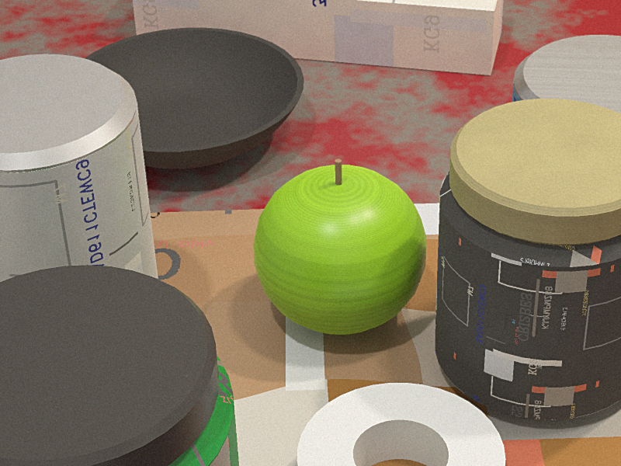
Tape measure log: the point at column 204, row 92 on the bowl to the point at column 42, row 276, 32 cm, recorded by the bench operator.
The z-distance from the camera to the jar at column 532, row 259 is 45.5 cm.
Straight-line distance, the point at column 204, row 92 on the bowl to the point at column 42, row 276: 32 cm.
